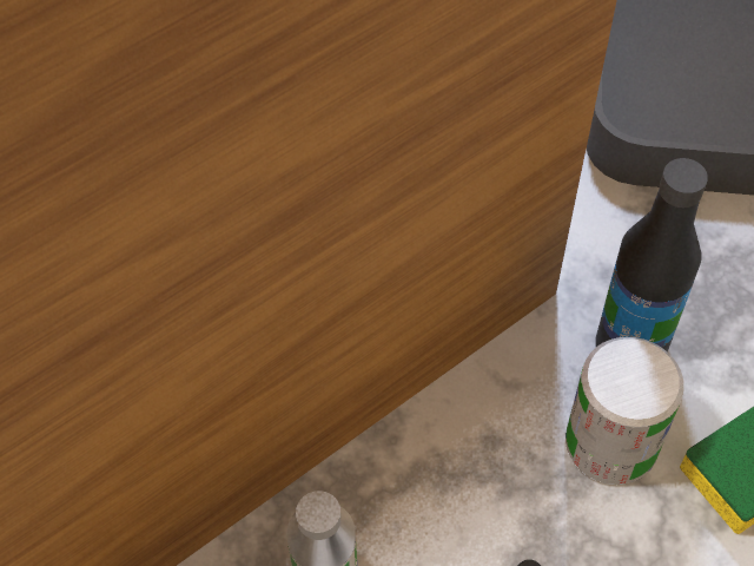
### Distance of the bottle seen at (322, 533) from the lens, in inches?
roughly 32.9 inches

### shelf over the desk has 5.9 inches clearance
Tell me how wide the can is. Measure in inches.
roughly 2.8 inches

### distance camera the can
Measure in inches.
roughly 35.2 inches

